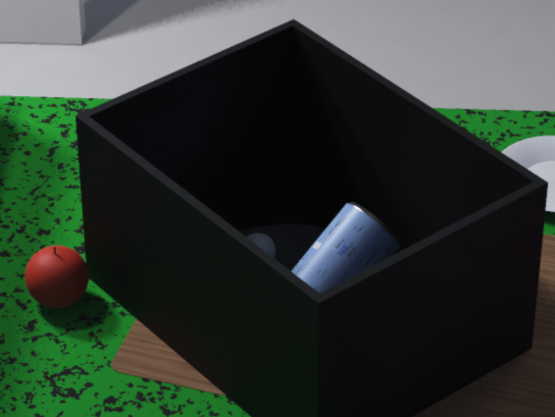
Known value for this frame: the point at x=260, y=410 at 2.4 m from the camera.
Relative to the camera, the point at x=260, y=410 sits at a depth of 2.4 m.
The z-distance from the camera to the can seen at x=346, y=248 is 2.5 m.
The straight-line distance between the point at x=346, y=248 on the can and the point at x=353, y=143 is 0.19 m.
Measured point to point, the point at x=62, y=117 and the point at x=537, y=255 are 0.79 m apart.
